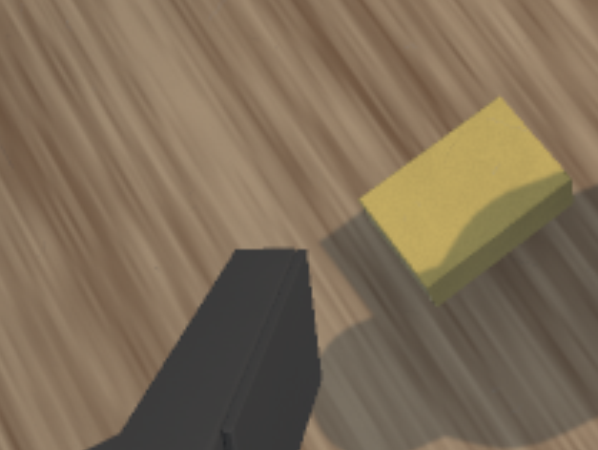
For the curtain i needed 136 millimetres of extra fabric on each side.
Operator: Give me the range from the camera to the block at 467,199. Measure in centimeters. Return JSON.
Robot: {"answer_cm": 27.4}
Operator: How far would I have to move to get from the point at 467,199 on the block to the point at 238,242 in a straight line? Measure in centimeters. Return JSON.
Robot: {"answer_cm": 6.3}
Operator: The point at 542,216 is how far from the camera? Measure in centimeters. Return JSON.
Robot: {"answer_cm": 27.9}
